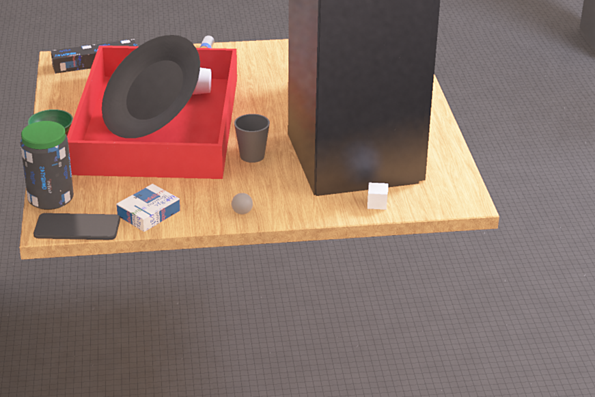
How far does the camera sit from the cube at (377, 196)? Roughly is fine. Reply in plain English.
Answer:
Estimated at 2.3 m.
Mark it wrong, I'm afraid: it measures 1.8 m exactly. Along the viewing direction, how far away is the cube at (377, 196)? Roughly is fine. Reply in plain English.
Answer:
The answer is 1.8 m.
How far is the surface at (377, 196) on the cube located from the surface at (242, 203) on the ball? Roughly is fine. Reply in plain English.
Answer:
Straight line: 0.2 m.
